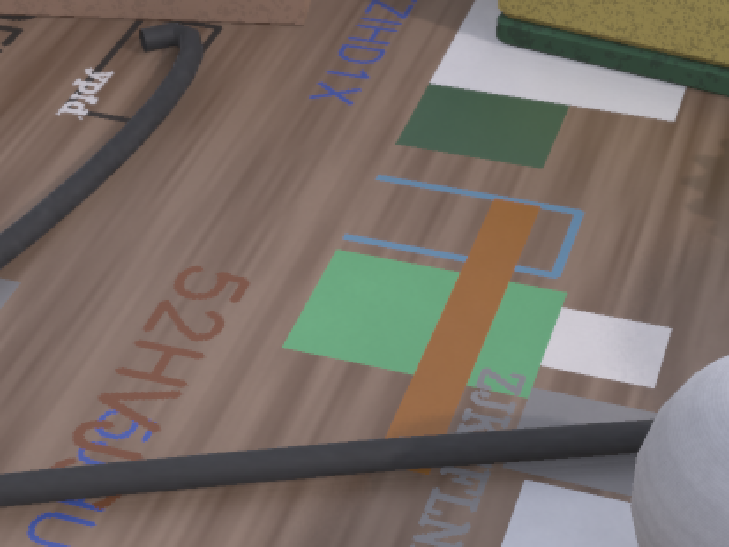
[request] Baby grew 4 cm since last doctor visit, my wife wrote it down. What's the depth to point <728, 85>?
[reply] 33.6 cm
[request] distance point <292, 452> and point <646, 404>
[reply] 5.8 cm
